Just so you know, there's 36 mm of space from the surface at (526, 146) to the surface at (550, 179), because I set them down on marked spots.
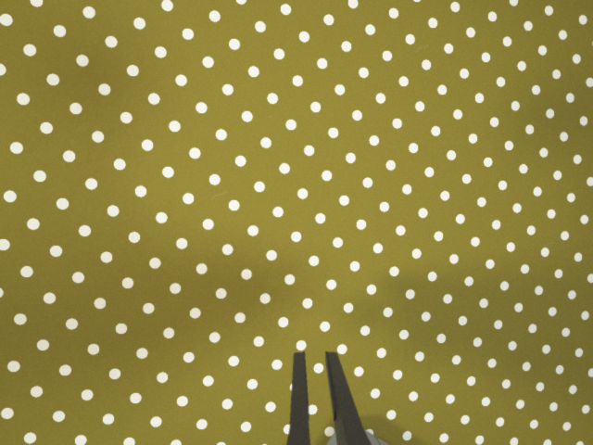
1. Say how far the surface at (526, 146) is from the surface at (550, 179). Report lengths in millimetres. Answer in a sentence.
Measured in 3D, the distance from the surface at (526, 146) to the surface at (550, 179) is 36 mm.
